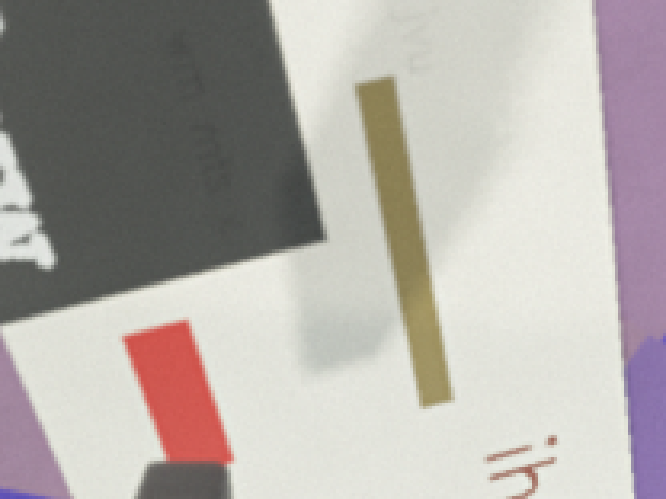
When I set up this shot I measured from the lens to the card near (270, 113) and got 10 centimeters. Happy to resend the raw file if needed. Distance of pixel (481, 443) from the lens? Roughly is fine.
About 12 centimeters
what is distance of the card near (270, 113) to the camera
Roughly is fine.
10 centimeters
